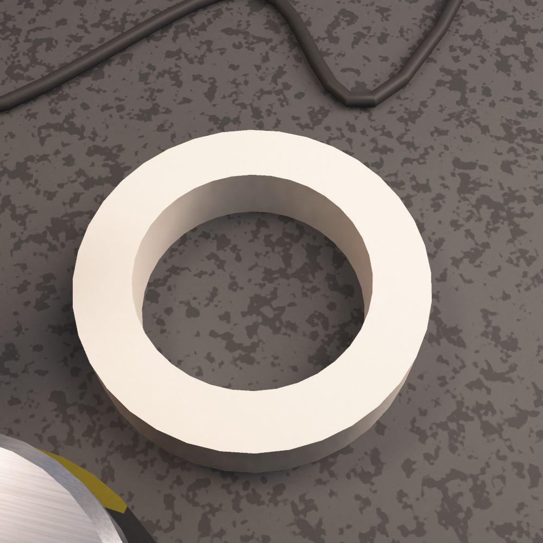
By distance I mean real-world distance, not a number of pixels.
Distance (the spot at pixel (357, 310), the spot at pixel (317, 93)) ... 9.4 cm
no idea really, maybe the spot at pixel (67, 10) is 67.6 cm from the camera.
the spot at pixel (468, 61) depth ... 32.9 cm
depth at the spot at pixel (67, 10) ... 34 cm
